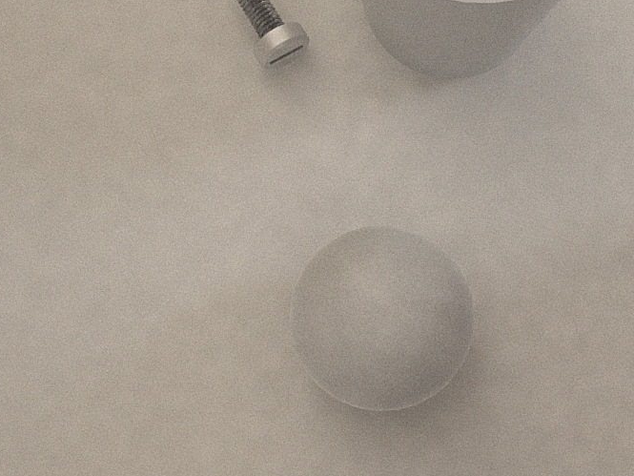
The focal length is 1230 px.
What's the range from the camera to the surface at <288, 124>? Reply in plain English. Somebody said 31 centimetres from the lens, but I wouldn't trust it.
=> The depth of the surface at <288, 124> is 42.3 centimetres.
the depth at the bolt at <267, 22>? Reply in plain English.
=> The range from the camera to the bolt at <267, 22> is 41.7 centimetres.
